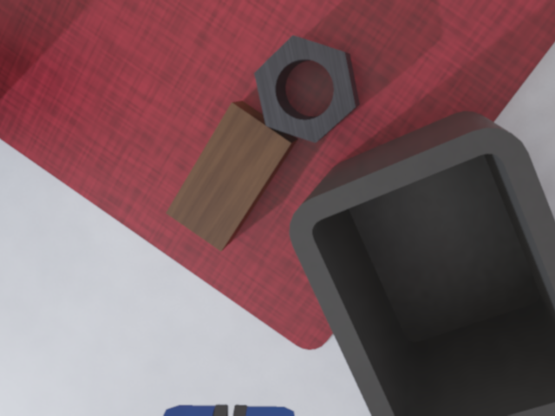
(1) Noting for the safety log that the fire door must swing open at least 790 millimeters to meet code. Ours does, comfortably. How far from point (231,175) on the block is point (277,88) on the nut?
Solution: 43 millimeters.
